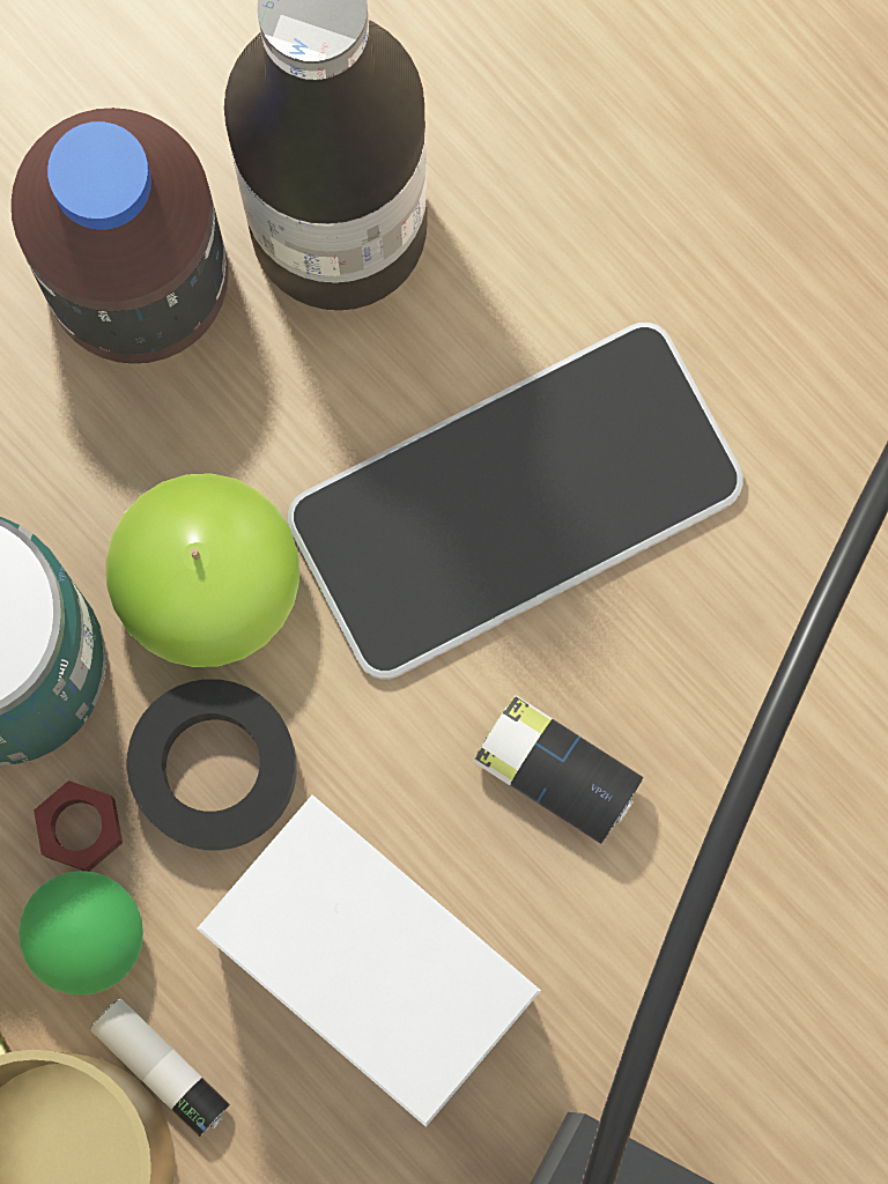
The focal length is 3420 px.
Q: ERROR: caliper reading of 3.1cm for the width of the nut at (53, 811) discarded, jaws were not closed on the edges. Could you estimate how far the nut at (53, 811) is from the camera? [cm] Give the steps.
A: True size ≈ 3.1 cm
Opposite edges: (33, 810), (122, 841)
Size in the image = √((122 − 33)² + (841 − 810)²) = 94 px
Depth = focal length × true size / size in the image = 3420 × 3.1 / 94 = 112.8 cm
